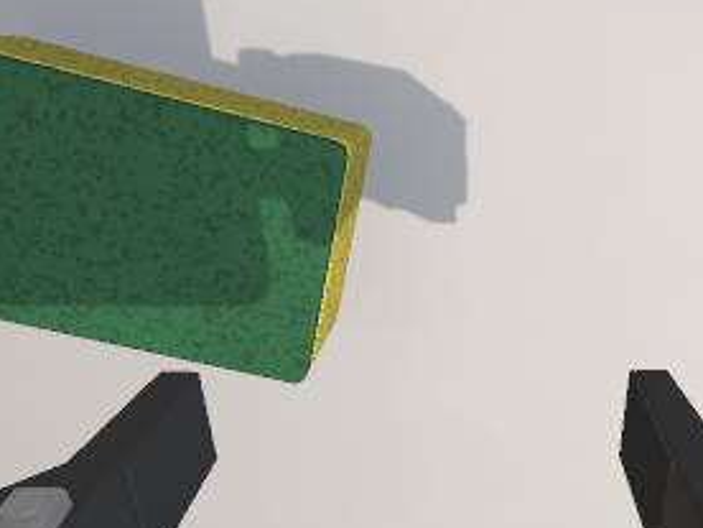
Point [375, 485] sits 215 mm from the camera.
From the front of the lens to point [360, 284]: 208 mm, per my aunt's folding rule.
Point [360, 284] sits 208 mm from the camera.
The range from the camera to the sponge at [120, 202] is 167 mm.
